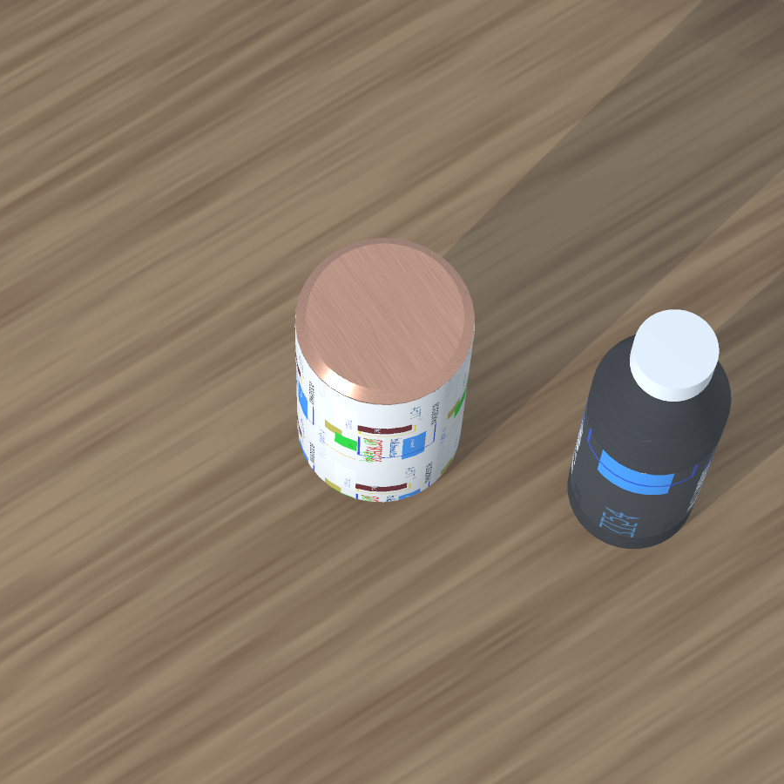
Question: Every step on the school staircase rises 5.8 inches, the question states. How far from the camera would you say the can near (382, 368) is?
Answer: 40 inches

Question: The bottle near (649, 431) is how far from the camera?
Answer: 39.7 inches

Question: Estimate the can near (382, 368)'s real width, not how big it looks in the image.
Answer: 2.5 inches

